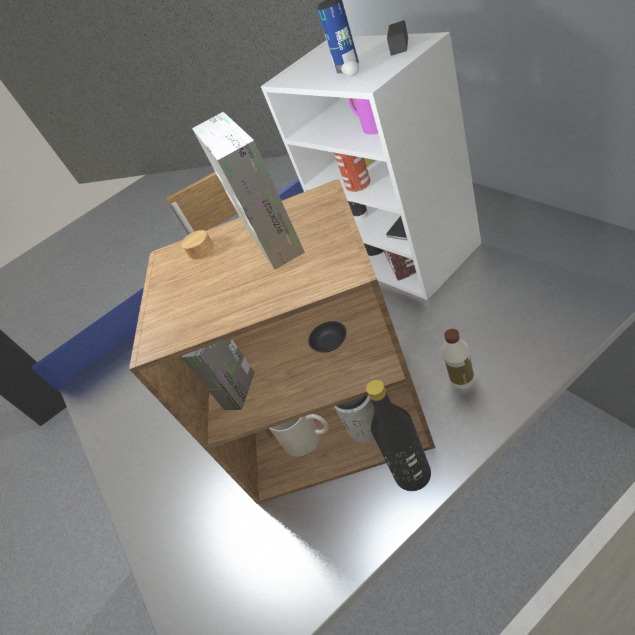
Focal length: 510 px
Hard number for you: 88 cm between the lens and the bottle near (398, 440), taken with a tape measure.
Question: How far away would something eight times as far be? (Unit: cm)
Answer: 704

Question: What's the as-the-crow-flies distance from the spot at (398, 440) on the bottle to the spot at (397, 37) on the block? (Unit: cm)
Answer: 80.9

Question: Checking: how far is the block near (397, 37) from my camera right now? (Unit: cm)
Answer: 104.8

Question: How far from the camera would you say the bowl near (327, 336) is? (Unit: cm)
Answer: 102.2

